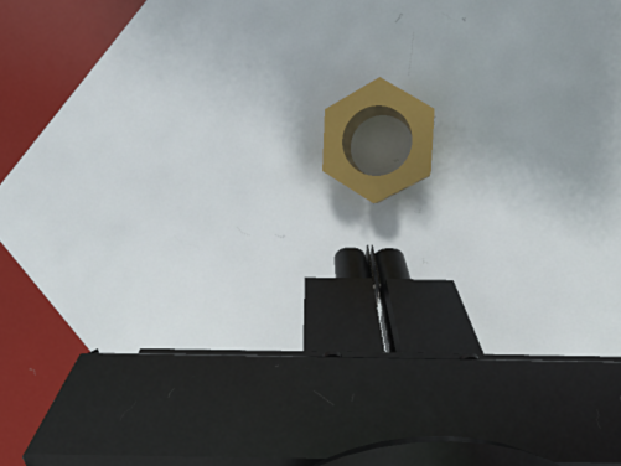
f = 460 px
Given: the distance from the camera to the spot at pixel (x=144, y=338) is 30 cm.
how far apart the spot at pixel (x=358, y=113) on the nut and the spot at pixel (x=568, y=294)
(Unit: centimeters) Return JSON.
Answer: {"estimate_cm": 14.3}
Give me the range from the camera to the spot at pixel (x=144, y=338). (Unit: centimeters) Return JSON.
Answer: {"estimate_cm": 30}
